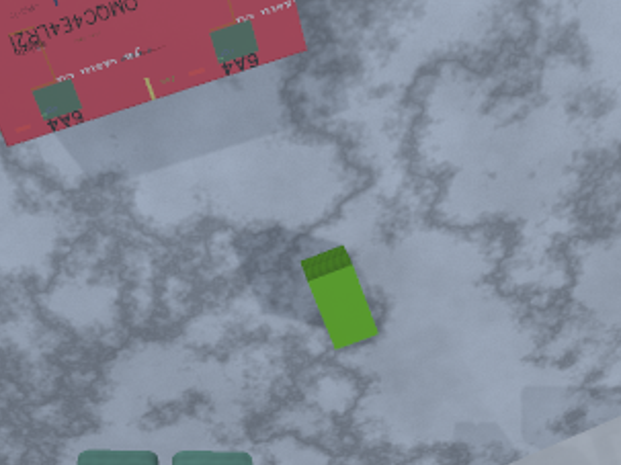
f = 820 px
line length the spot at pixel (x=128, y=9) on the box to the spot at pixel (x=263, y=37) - 4.7 cm
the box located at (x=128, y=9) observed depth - 26.6 cm
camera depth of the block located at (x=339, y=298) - 38.7 cm
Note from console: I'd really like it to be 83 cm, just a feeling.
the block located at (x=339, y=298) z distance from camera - 38.7 cm
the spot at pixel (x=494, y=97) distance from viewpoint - 37.4 cm
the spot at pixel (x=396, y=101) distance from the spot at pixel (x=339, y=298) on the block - 9.3 cm
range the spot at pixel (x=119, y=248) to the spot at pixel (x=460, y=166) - 16 cm
